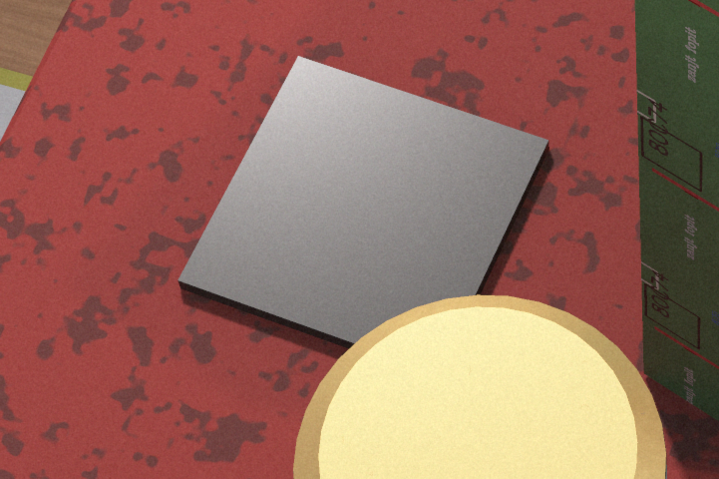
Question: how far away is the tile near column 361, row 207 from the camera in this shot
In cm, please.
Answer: The tile near column 361, row 207 sits about 57.5 cm away.

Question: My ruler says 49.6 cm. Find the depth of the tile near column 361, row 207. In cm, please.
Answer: Depth: 49.6 cm.

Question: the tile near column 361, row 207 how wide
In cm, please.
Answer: 4.9 cm

